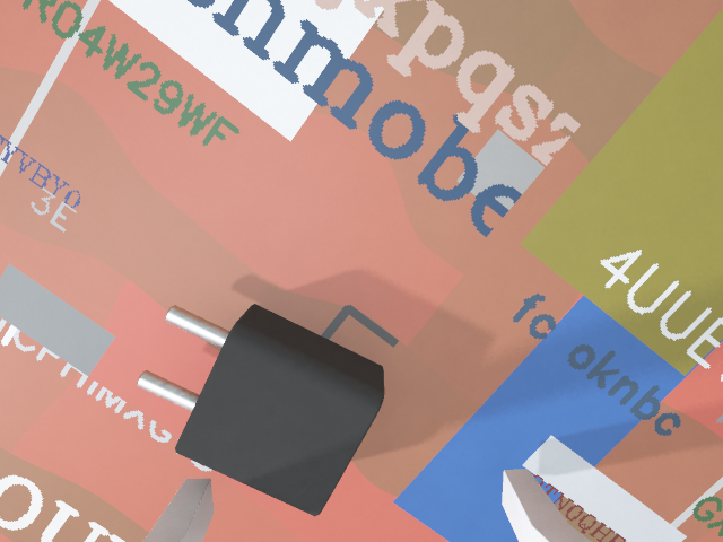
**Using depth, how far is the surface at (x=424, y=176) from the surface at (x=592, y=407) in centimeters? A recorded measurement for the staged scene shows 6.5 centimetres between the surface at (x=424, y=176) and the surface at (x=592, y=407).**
You said it's 6.5 centimetres.

